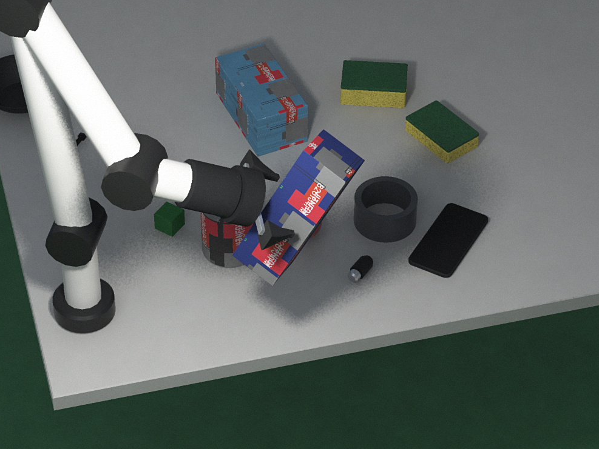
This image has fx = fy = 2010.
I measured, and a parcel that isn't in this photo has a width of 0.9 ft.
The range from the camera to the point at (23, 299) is 12.7 ft.
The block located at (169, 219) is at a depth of 10 ft.
